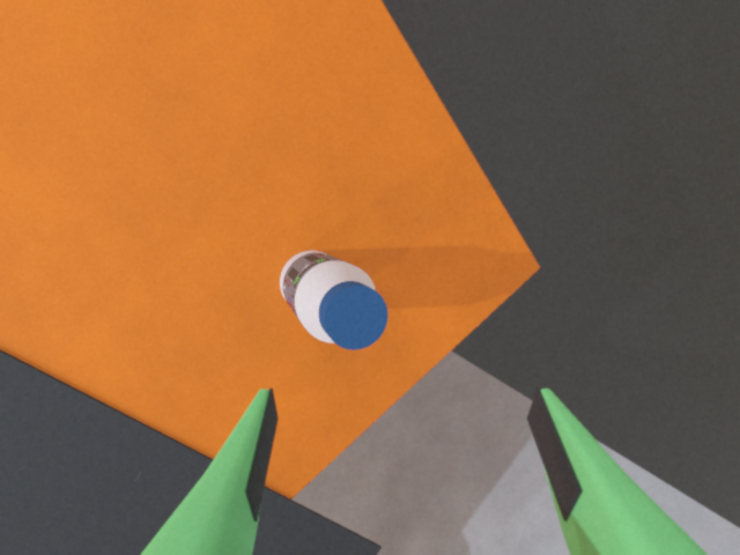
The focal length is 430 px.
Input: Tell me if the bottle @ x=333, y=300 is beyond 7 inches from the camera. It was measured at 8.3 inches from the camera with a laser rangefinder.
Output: yes
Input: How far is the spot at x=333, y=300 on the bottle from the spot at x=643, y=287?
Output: Straight line: 60.4 inches.
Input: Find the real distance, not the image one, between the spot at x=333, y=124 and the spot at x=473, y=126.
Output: 36.6 inches
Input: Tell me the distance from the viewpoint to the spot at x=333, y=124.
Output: The camera is 12.3 inches from the spot at x=333, y=124.
